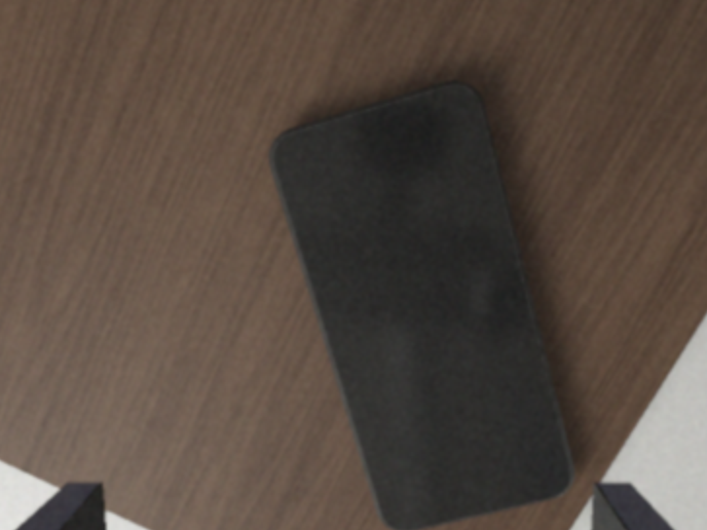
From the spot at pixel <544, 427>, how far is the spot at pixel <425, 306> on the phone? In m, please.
0.058 m
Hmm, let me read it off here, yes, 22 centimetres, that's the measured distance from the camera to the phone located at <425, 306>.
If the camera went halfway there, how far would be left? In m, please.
0.11 m
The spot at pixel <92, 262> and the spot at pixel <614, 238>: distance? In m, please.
0.17 m
